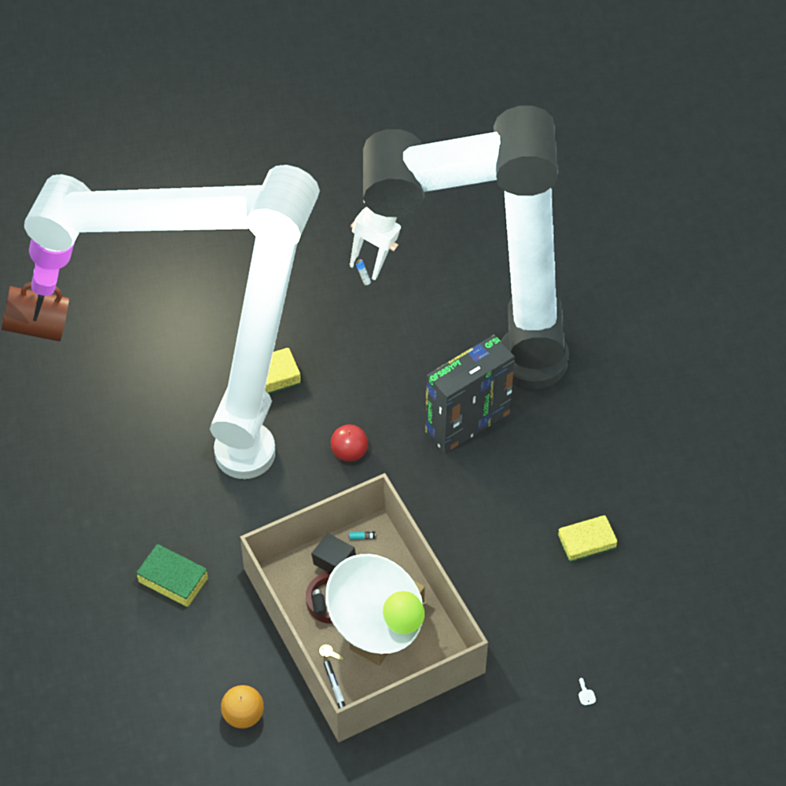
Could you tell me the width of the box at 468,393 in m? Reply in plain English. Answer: For the box at 468,393, the width is 0.21m.
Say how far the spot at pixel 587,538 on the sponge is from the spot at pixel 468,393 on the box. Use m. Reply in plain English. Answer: The vector from the spot at pixel 587,538 on the sponge to the spot at pixel 468,393 on the box has a length of 0.36m.
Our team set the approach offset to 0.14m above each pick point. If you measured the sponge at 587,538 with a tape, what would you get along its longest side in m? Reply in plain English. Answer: The longest visible dimension of the sponge at 587,538 is 0.1m.
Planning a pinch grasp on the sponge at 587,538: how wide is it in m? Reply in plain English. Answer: The physical width of the sponge at 587,538 comes out to 0.07m.
